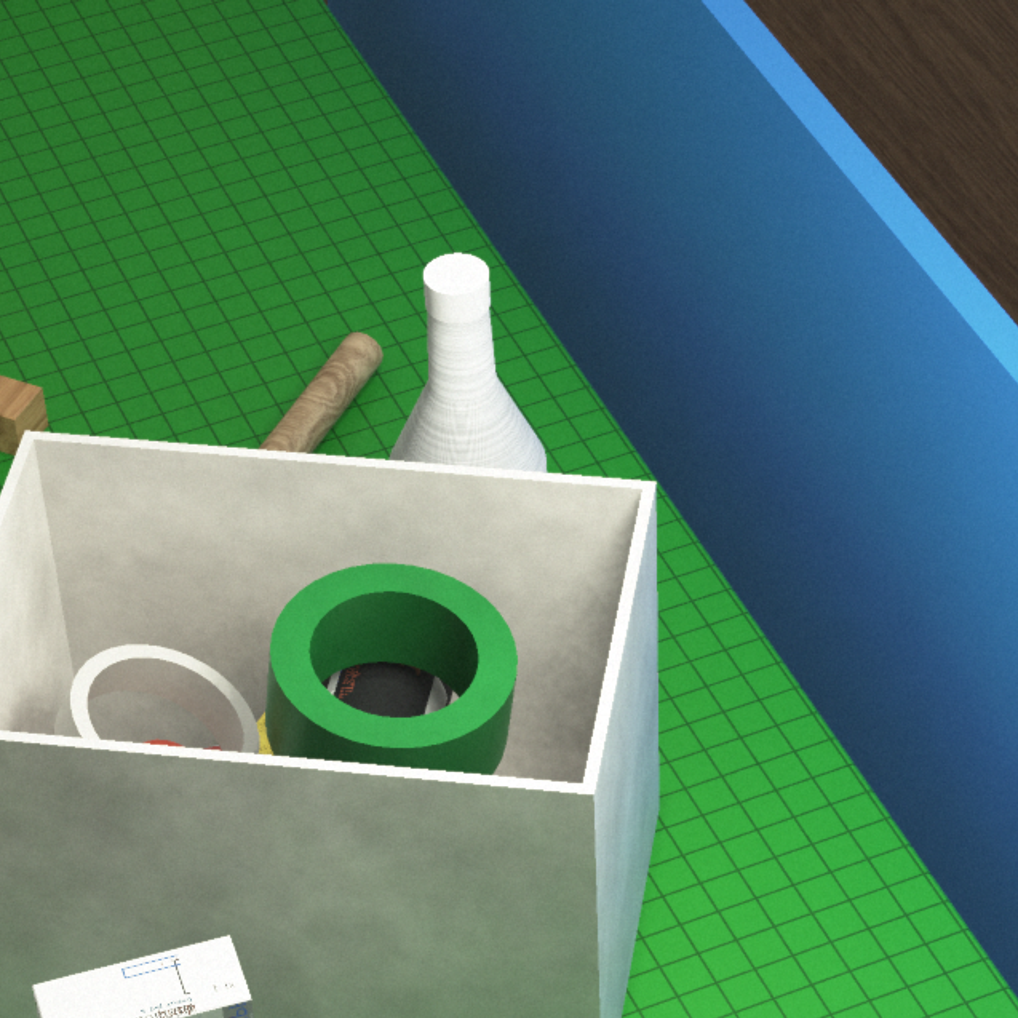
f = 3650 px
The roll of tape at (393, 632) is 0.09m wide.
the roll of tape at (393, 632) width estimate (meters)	0.09
